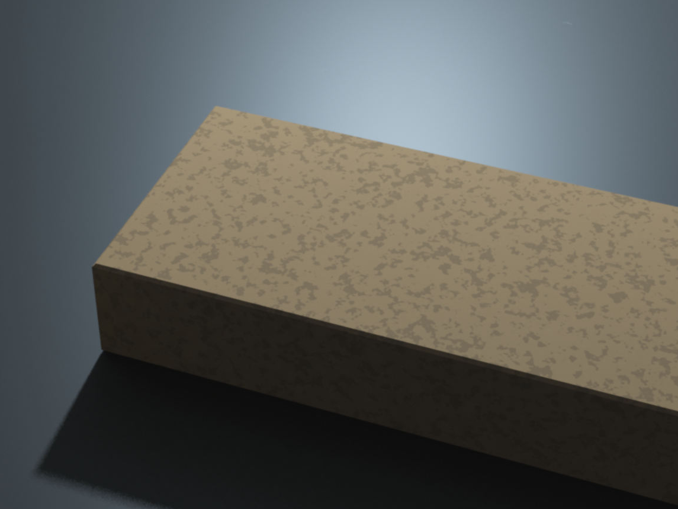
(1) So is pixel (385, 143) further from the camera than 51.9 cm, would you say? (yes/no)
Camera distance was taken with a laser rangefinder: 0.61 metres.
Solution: Yes.
